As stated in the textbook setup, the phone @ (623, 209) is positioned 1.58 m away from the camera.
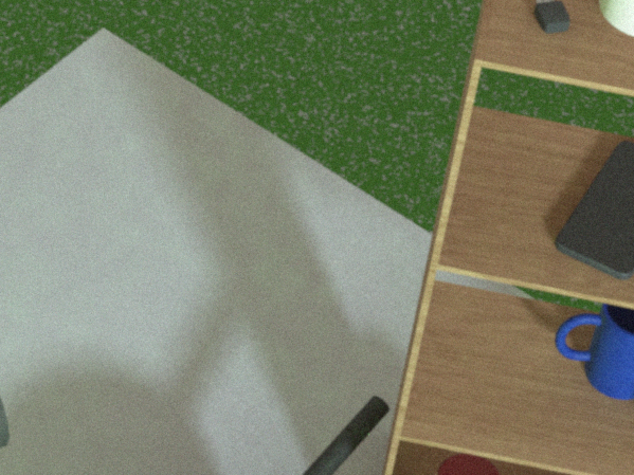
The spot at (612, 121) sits 2.88 m from the camera.
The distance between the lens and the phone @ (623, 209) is 1.58 m.
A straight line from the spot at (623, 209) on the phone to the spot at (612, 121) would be 1.31 m long.
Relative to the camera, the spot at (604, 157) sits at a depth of 1.62 m.
